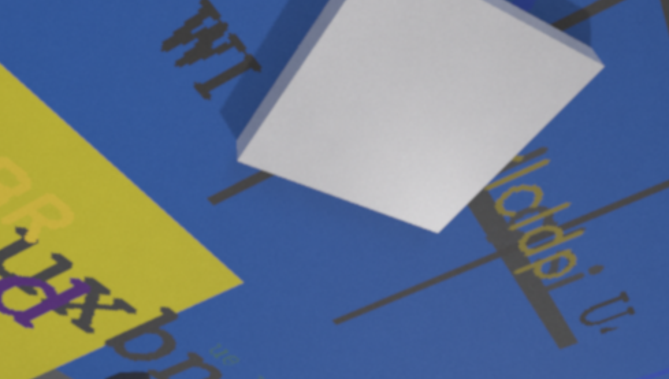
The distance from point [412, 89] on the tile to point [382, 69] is 1 centimetre.
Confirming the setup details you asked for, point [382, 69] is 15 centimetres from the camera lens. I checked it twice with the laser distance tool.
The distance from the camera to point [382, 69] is 15 centimetres.
